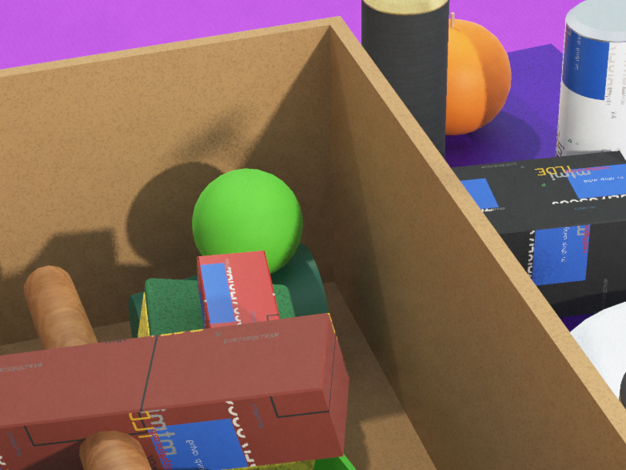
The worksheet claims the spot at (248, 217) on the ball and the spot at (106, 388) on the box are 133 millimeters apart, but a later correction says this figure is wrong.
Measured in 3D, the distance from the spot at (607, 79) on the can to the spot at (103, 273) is 308 millimeters.
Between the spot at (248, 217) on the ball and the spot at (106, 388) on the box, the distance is 173 millimeters.
